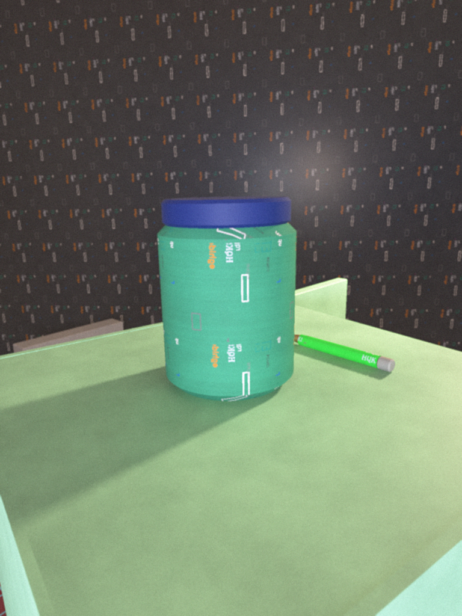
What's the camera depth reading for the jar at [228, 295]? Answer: 23.9 centimeters
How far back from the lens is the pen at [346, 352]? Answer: 31.6 centimeters
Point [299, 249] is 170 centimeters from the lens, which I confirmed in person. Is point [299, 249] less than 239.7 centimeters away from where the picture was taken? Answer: yes
